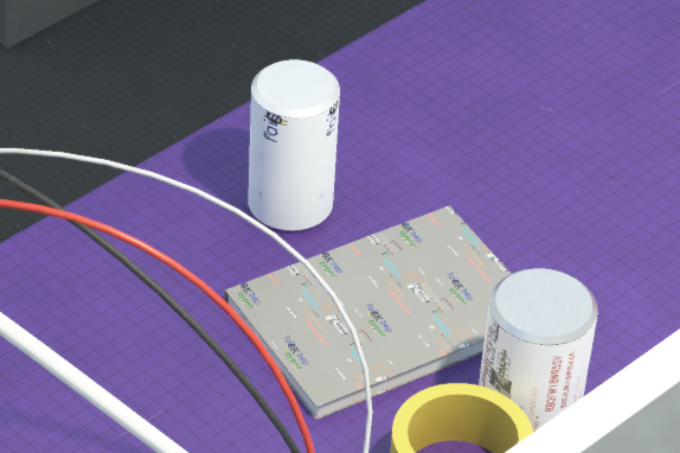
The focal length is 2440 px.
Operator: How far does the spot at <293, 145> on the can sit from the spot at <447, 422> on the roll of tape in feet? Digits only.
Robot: 0.8
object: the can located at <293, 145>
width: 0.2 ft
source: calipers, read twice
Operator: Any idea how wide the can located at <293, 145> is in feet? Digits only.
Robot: 0.2
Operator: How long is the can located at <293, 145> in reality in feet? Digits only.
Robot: 0.4
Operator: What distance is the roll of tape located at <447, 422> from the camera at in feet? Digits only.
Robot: 5.4
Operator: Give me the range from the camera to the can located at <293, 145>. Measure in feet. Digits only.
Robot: 5.7
